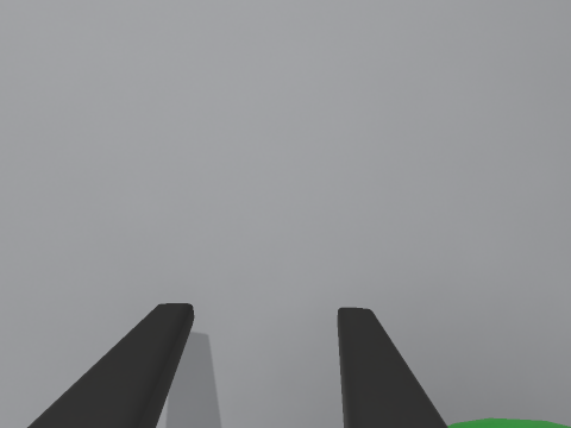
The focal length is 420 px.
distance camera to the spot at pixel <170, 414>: 10 cm
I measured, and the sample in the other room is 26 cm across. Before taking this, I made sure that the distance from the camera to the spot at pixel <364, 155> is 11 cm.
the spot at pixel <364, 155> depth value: 11 cm
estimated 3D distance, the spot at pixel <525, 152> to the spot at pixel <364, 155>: 5 cm
